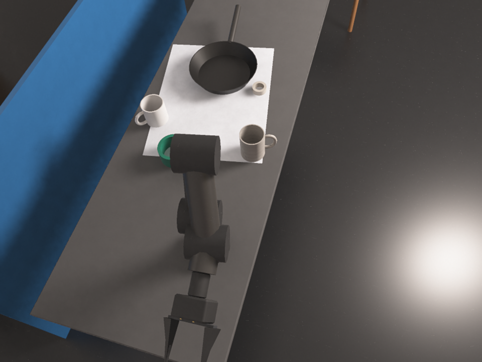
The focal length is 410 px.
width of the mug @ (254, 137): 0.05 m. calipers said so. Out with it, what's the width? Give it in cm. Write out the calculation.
Actual size ≈ 5.0 cm (given)
So the width is 5.0 cm.
